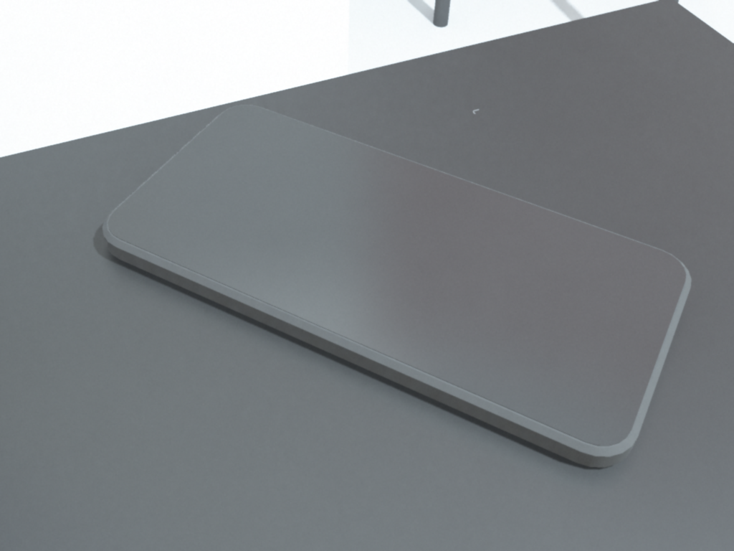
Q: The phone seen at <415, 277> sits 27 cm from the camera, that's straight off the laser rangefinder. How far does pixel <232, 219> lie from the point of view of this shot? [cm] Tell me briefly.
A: Depth: 28.5 cm.
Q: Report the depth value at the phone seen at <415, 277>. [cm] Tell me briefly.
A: Using the given value, 27 cm.
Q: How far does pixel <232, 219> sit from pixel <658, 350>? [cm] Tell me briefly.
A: It comes to 14.3 cm.
